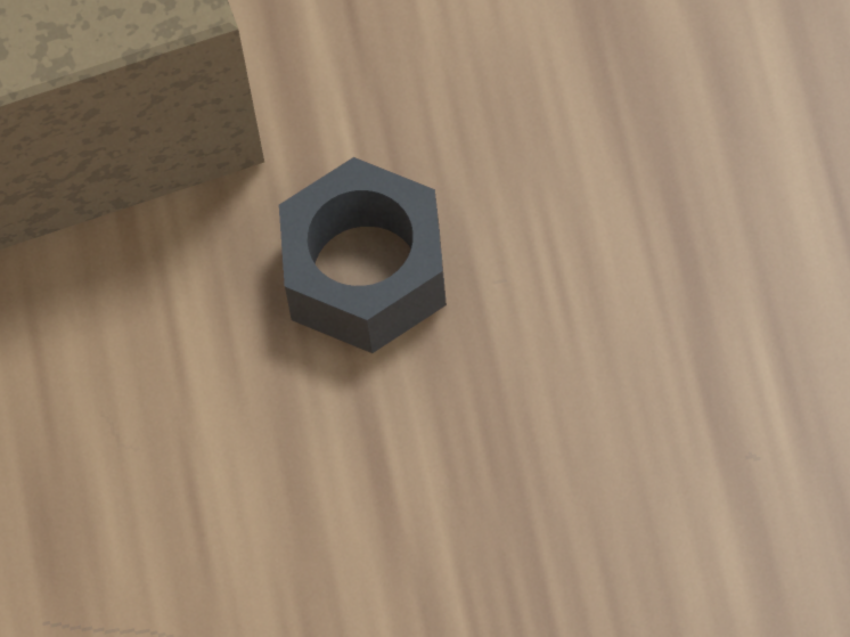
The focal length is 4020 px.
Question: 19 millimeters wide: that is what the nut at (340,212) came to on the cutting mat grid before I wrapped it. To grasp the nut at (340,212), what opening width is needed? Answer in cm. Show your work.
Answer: Physical size = 1.9 cm (your figure)
No estimate is needed, so the answer is 1.9 cm.
